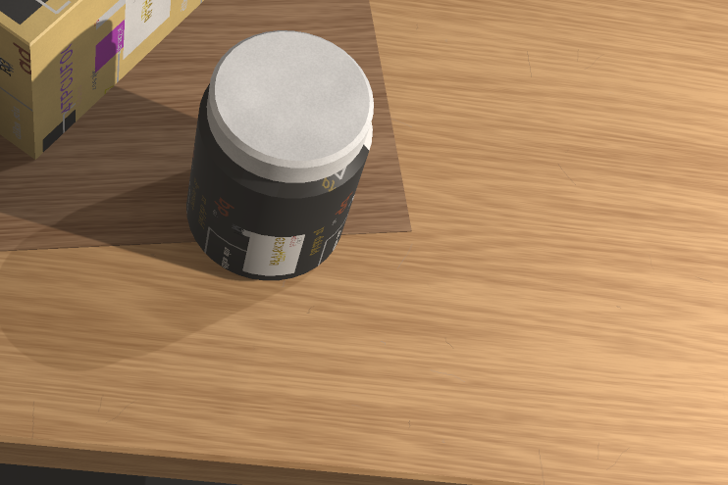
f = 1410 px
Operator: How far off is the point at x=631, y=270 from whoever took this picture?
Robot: 64.7 cm
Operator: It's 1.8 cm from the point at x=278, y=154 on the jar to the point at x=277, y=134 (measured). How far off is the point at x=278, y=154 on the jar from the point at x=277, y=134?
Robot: 1.8 cm
